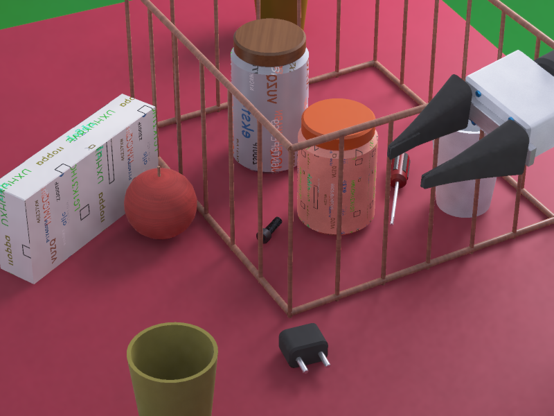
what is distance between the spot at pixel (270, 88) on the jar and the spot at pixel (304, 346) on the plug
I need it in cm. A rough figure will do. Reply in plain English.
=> Just about 28 cm.
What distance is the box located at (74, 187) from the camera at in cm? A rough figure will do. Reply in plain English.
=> About 137 cm.
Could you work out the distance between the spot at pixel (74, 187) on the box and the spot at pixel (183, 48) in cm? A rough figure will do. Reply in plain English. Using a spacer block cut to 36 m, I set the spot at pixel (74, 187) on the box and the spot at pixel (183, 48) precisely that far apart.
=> Roughly 36 cm. The 36 m figure must have the wrong number or unit.
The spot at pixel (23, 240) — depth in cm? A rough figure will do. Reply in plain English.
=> About 135 cm from the camera.
